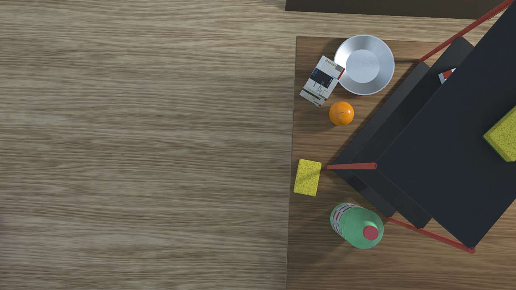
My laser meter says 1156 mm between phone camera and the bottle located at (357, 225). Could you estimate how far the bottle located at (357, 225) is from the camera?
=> 1156 mm.
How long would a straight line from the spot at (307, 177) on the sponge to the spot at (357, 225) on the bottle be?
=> 277 mm.
